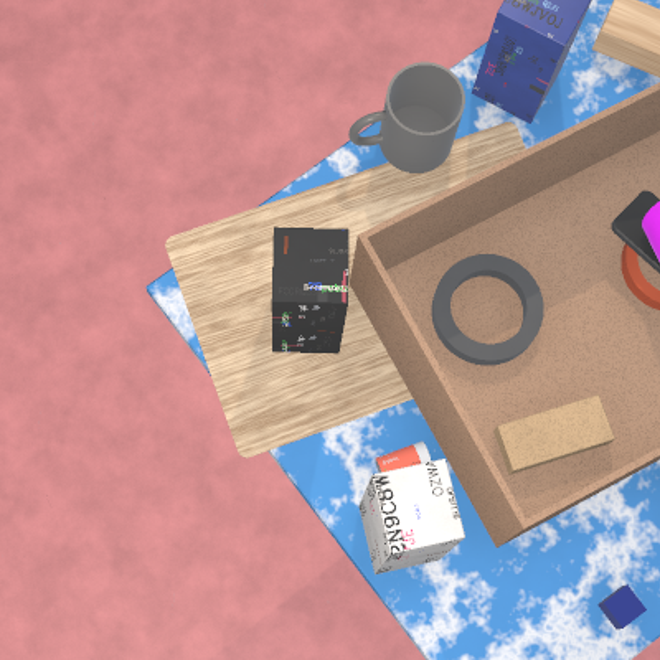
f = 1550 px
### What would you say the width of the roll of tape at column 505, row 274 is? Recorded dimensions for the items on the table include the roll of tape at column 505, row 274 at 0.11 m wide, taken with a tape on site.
0.11 m.

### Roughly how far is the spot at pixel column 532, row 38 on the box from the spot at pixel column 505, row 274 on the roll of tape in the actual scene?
0.24 m.

